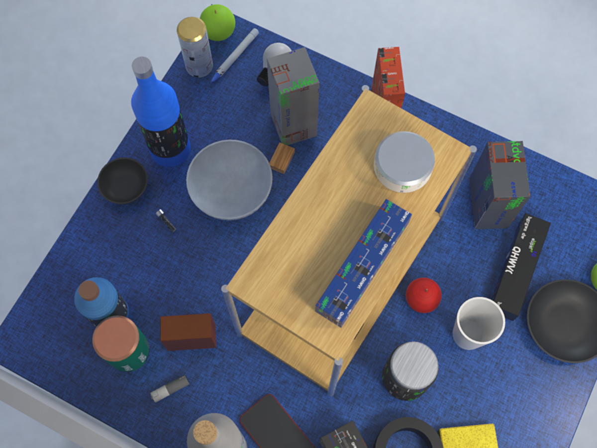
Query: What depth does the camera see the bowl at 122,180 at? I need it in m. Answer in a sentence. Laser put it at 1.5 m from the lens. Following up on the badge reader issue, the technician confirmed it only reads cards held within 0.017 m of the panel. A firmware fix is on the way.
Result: The distance between the lens and the bowl at 122,180 is 1.5 m.
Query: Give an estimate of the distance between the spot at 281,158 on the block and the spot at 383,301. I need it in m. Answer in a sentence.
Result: The segment joining the spot at 281,158 on the block and the spot at 383,301 has a length of 0.32 m.
